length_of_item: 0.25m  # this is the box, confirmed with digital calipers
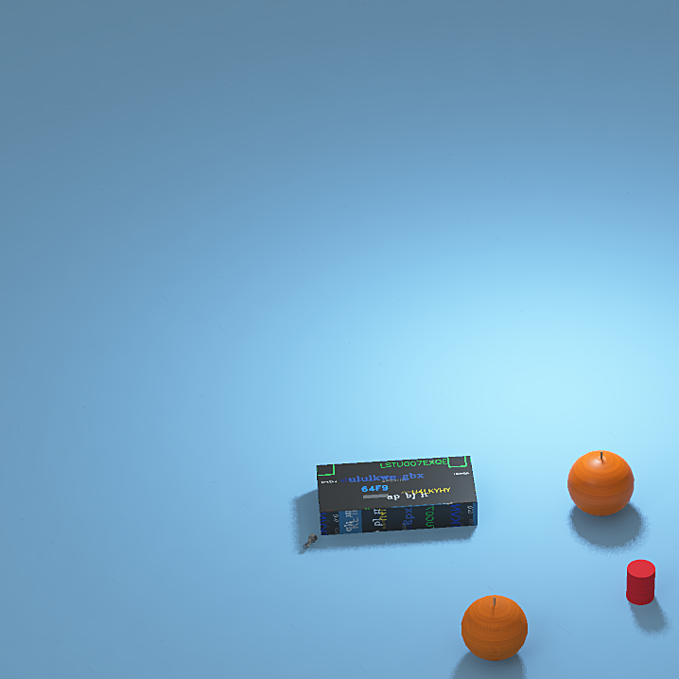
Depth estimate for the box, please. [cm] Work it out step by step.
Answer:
Real size = 25.0 cm (from the question)
Endpoints: (319, 500), (474, 490)
Size in pixels = sqrt((474 - 319)**2 + (500 - 490)**2) = 155 px
Focal length ~ 2840 px
Depth = focal length * real size / size in pixels = 2840 * 25.0 / 155 = 458.1 cm
